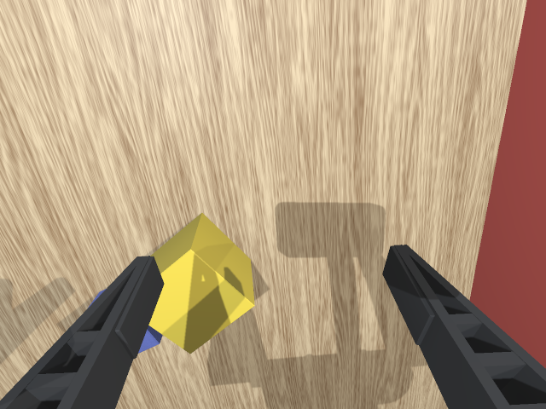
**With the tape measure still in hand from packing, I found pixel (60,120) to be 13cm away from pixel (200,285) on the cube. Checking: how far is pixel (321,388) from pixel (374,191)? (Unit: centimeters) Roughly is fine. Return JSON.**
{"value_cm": 21}

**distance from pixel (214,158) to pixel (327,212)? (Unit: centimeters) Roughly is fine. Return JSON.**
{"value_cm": 9}

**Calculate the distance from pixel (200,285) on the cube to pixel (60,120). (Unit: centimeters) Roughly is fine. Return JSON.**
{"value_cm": 13}

